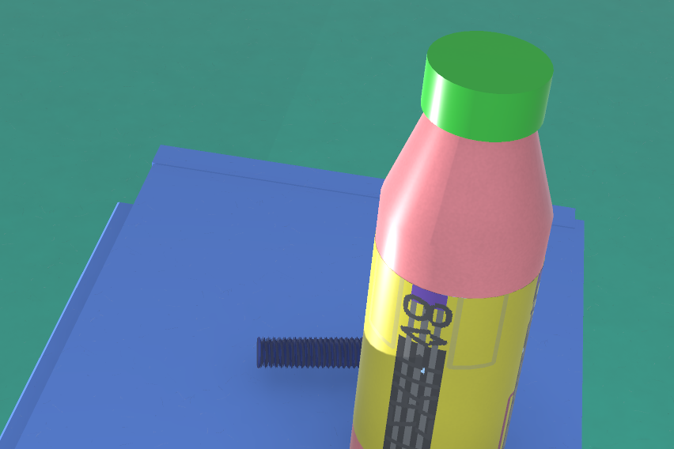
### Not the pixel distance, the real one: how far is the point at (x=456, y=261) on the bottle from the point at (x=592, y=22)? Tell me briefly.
Approximately 3273 mm.

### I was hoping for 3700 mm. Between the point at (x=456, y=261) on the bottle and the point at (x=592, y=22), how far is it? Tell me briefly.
Looks like 3273 mm.

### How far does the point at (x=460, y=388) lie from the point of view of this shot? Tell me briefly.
356 mm.

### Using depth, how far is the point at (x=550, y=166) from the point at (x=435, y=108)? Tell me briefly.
About 2655 mm apart.

